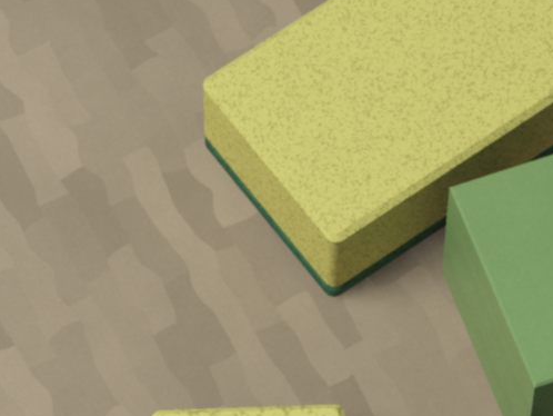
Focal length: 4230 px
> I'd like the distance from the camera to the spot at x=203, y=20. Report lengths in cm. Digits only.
133
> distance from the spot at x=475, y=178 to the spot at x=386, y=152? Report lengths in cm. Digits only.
3
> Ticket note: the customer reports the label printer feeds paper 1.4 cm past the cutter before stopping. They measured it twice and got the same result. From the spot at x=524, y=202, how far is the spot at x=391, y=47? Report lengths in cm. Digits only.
7
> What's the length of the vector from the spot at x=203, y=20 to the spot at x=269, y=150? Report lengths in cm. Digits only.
8
